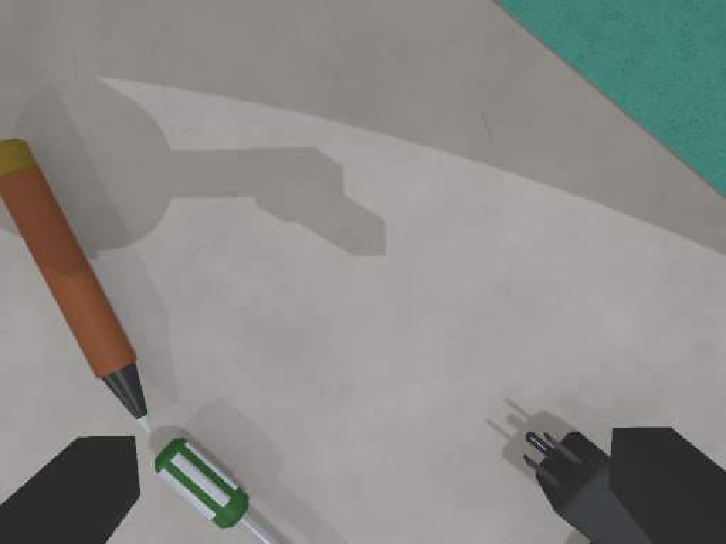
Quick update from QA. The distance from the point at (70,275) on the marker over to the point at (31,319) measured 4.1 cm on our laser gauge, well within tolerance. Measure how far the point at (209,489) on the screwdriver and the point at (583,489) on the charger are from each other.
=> I get 15.6 cm.
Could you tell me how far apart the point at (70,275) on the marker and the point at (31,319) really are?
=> Straight line: 4.1 cm.
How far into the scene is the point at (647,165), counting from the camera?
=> 22 cm.
